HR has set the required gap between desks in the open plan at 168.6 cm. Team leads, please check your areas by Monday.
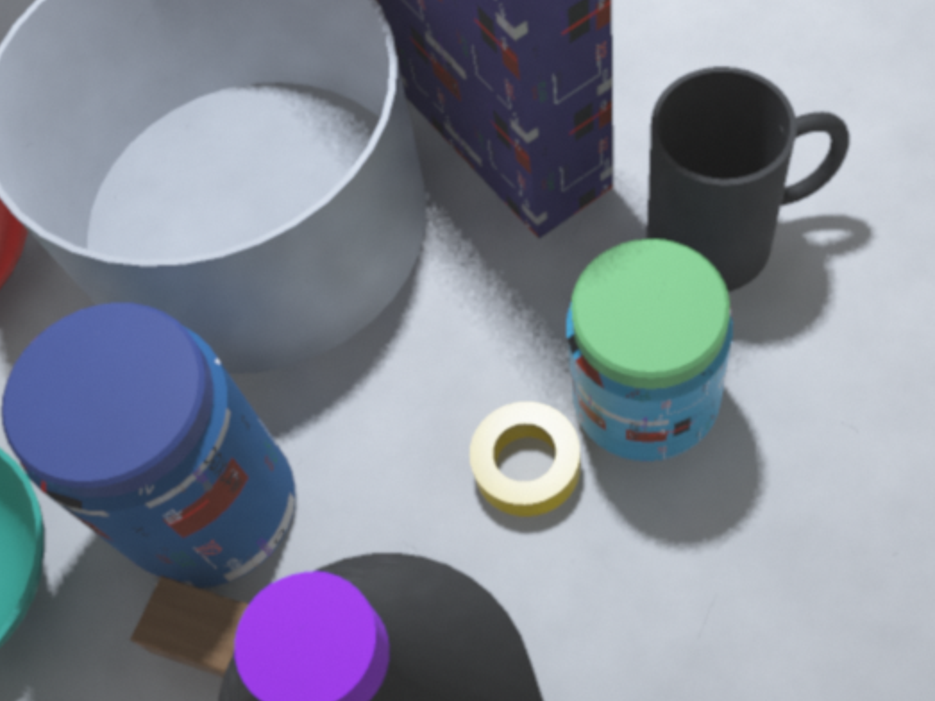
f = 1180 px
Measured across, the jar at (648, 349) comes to 7.2 cm.
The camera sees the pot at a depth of 69 cm.
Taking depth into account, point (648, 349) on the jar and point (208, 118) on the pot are 33.7 cm apart.
